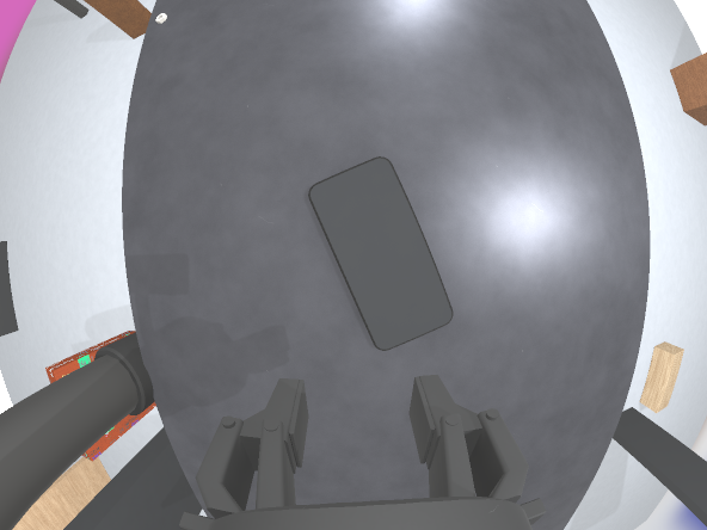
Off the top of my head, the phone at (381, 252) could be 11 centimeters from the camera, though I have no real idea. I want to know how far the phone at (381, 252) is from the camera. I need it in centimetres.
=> Approx. 22.4 centimeters
